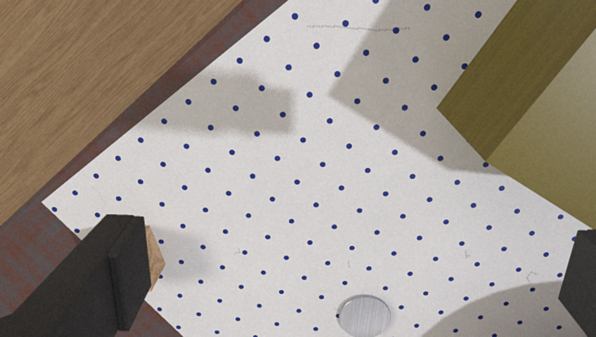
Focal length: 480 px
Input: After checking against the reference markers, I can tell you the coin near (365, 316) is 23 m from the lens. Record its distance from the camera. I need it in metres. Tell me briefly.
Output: About 0.226 m, going by the photo. Is 23 m a typo?
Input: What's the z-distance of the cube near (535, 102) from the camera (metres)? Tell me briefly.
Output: Roughly 0.128 m from the viewpoint.
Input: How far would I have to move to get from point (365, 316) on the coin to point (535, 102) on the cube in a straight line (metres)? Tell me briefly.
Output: Somewhere around 0.136 m.
